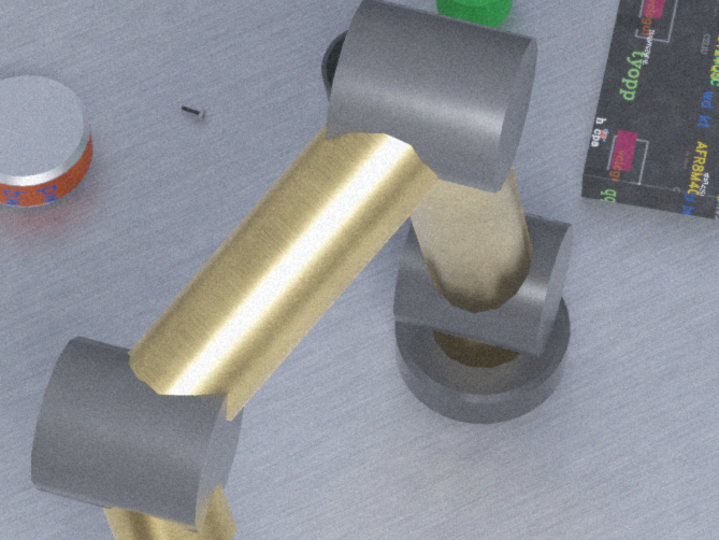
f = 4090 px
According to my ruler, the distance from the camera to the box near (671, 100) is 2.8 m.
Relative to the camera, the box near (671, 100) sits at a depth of 2.8 m.
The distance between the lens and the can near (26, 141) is 2.8 m.
